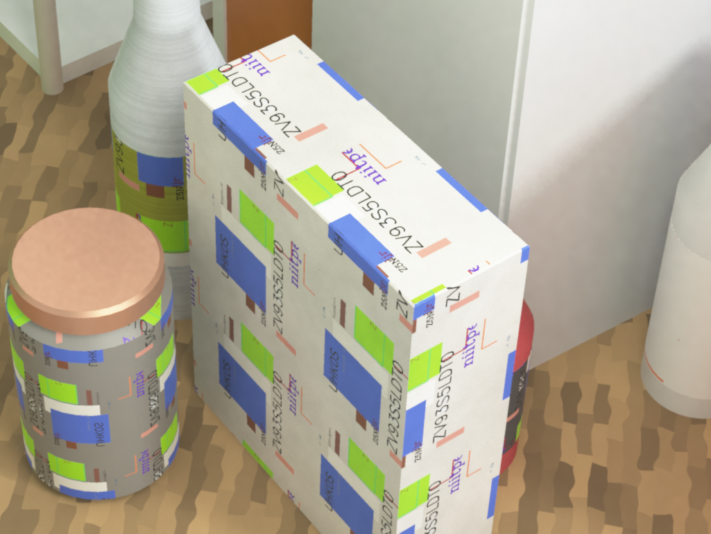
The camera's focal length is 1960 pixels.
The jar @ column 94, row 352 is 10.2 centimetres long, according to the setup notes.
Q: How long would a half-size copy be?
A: 5.1 centimetres
